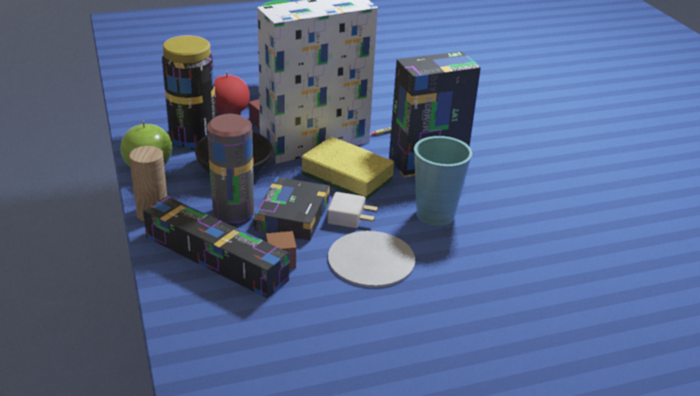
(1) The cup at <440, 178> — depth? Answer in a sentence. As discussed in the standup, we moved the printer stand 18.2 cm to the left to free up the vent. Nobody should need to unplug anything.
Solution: I'd estimate 99.6 cm.
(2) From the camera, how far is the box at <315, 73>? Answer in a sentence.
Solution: The camera is 110.8 cm from the box at <315, 73>.
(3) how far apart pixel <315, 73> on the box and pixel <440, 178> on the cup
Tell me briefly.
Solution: Around 24.1 cm, point to point.
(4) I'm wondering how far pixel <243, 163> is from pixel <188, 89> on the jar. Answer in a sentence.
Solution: They're about 19.7 cm apart.
